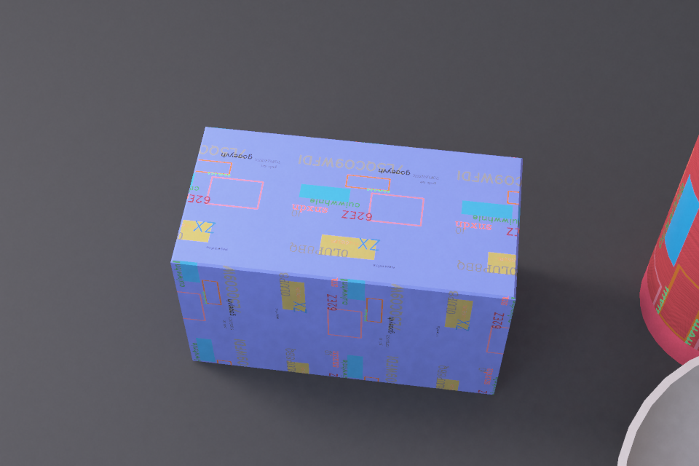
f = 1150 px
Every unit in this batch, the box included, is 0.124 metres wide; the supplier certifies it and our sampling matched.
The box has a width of 0.124 metres.
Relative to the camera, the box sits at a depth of 0.417 metres.
